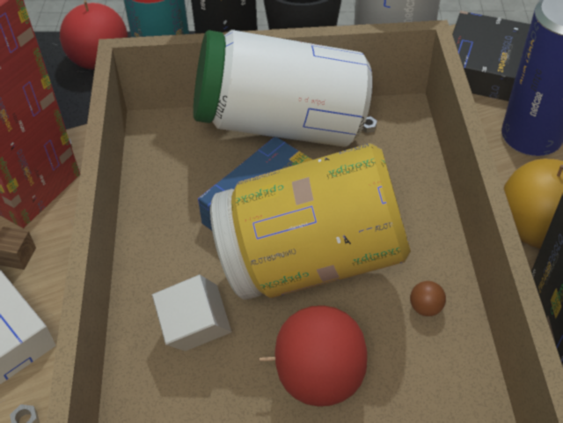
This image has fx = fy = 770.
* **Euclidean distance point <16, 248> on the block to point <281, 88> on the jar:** 24 centimeters.
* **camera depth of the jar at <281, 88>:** 58 centimeters.
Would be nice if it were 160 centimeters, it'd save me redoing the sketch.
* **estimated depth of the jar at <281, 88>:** 58 centimeters.
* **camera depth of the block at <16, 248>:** 58 centimeters.
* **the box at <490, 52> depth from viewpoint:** 70 centimeters.
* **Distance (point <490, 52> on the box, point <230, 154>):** 26 centimeters.
